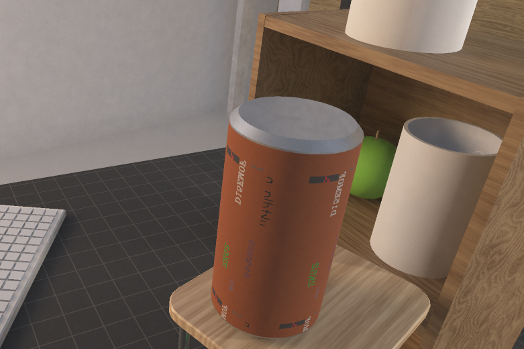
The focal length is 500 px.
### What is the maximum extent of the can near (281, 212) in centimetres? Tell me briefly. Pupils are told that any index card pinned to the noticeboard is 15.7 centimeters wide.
13.1 centimeters, roughly.

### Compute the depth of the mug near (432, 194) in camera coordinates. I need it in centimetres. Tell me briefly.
I'd say 38.2 centimeters.

